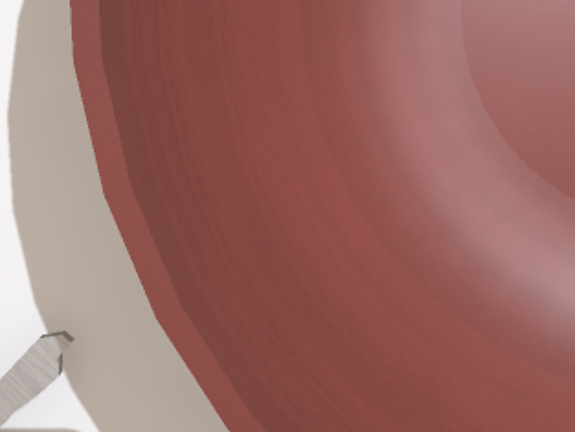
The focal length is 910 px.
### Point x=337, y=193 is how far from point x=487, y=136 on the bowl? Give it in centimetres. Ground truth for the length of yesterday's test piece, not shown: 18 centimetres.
2.5 centimetres.

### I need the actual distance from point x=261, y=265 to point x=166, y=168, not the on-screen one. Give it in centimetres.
1.9 centimetres.

